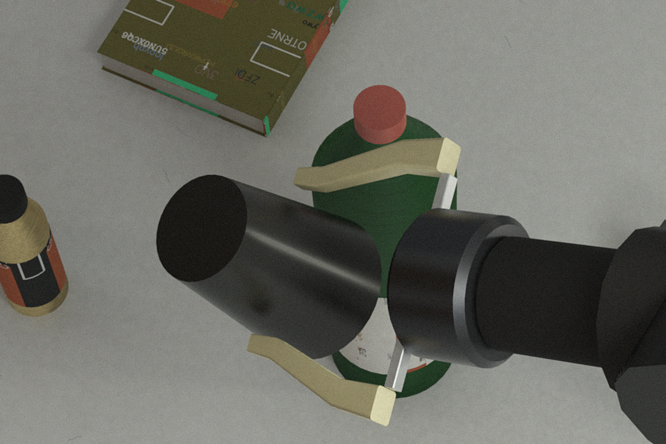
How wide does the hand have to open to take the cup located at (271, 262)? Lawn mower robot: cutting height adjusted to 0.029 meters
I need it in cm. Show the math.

Depth ≈ 114.5 cm
Edge pixels: (240, 323), (294, 200)
Size in the image = √((294 − 240)² + (323 − 200)²) = 134 px
Focal length ≈ 2190 px
Physical size = depth × size in the image ÷ focal length = 114.5 × 134 ÷ 2190 = 7.0 cm
